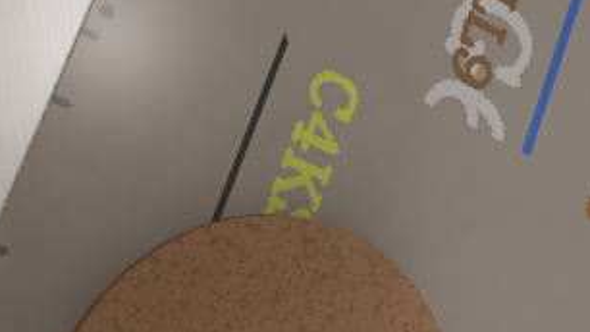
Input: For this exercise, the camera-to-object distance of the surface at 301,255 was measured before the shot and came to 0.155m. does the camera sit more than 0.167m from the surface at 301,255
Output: no
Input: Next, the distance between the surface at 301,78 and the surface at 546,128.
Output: about 0.062m
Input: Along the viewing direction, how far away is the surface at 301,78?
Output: about 0.159m
